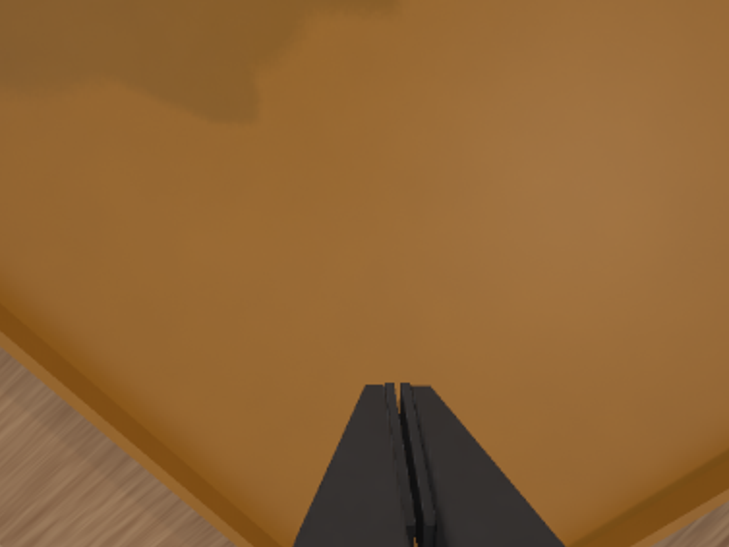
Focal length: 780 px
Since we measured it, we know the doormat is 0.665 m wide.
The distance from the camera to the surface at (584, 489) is 0.224 m.
